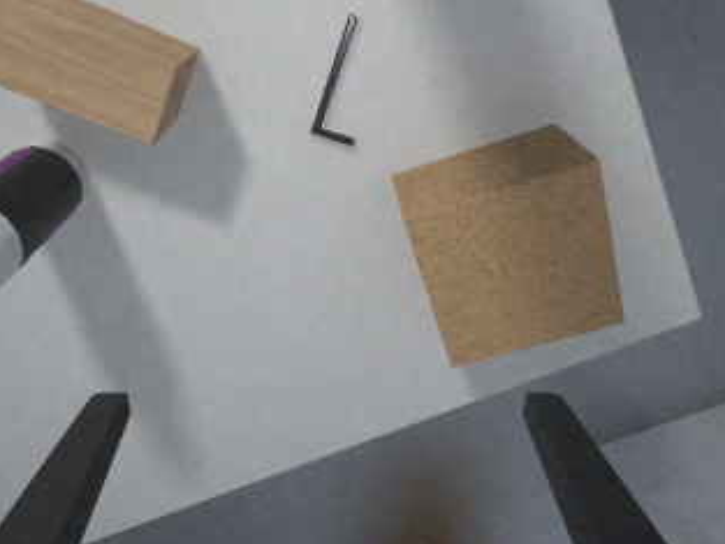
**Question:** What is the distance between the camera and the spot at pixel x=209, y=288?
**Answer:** about 45.2 centimetres

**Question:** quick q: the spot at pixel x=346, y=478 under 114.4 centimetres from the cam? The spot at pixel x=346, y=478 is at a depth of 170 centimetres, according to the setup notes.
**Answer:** nope

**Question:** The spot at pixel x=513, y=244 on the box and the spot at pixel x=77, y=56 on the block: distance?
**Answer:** about 26.6 centimetres

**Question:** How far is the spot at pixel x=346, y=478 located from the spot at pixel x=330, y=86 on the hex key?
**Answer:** about 153.1 centimetres

